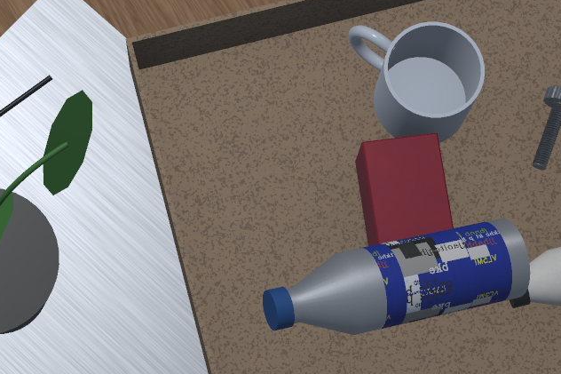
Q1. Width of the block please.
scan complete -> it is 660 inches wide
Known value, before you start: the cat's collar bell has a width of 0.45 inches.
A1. It looks closer to 2.7 inches, so I'd double-check that 660 inches.

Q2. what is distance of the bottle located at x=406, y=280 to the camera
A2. Depth: 47 inches.

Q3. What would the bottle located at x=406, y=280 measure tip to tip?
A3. I'd say 7.9 inches.

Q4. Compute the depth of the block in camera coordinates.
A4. It's about 50.1 inches away.

